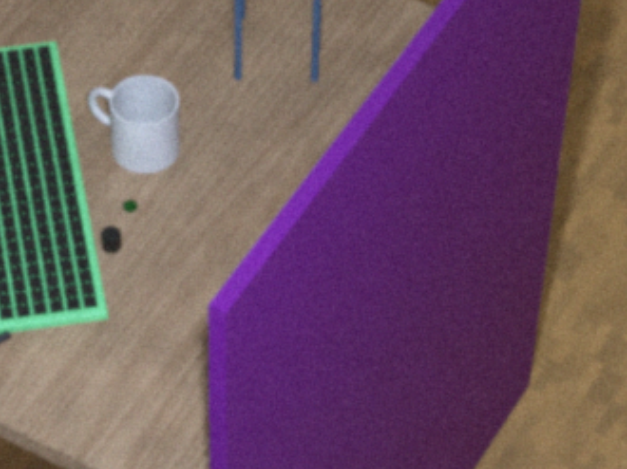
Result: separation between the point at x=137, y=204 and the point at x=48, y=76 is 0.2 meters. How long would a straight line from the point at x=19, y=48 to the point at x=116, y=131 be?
0.2 meters.
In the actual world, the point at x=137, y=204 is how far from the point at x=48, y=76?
0.2 meters.
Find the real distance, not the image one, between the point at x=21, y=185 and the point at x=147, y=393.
0.3 meters.
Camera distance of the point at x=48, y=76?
3 meters.
